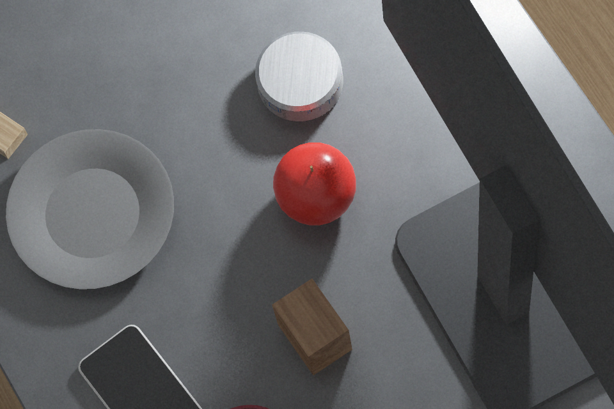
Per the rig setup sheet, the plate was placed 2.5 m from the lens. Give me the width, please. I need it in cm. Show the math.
Depth ≈ 250.0 cm (given)
Opposite edges: (6, 209), (173, 209)
Size in the image = 173 - 6 = 167 px
Focal length ≈ 2100 px
Real size = depth · size in the image / focal length = 250.0 · 167 / 2100 = 19.9 cm
